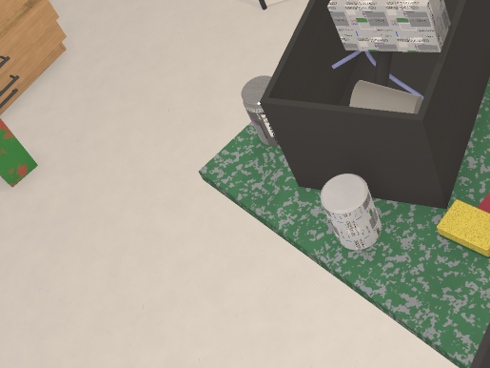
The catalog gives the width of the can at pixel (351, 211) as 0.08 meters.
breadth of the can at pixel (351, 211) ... 0.08 meters
